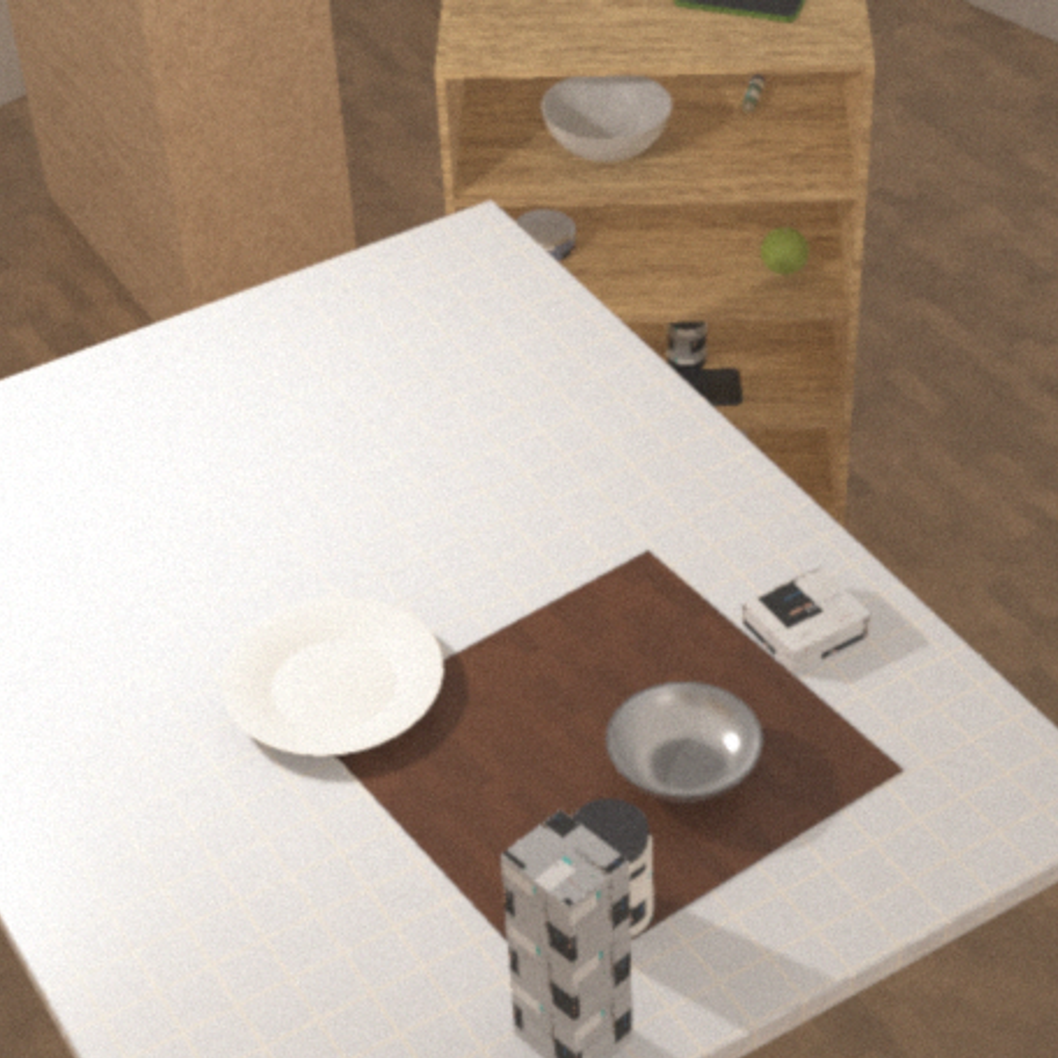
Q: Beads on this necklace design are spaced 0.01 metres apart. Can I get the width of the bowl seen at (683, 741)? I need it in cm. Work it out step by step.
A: Distance: about 197.8 cm
Endpoints: (606, 742), (759, 742)
Span in the image = 759 - 606 = 153 px
Focal length: about 2350 px
True span = distance * span in the image / focal length = 197.8 * 153 / 2350 = 12.9 cm
